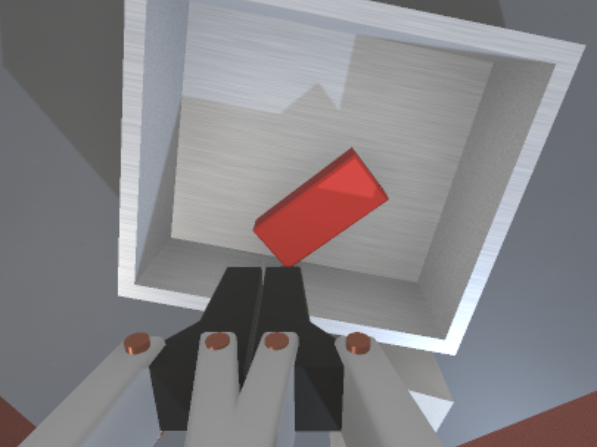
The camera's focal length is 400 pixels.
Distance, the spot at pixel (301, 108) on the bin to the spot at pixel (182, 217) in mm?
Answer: 85 millimetres.
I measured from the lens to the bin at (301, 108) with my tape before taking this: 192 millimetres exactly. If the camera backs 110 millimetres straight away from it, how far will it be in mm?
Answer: 302 millimetres.
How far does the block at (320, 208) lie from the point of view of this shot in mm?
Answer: 192 millimetres.
